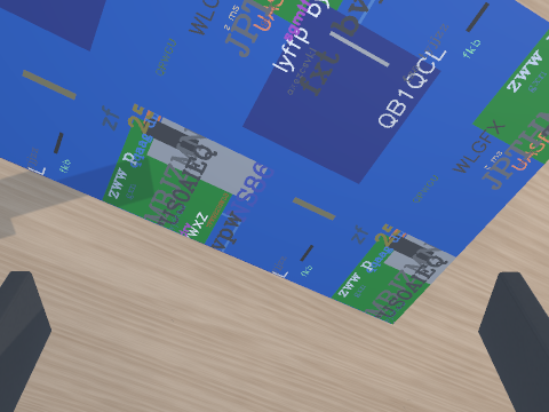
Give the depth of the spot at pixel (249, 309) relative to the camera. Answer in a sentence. The spot at pixel (249, 309) sits 28.5 centimetres from the camera.
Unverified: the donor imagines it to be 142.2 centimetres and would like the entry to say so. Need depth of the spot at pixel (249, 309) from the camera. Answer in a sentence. Relative to the camera, the spot at pixel (249, 309) sits at a depth of 28.5 centimetres.
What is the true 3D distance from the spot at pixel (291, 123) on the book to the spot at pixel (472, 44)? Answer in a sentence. The straight-line distance between the spot at pixel (291, 123) on the book and the spot at pixel (472, 44) is 7.4 centimetres.
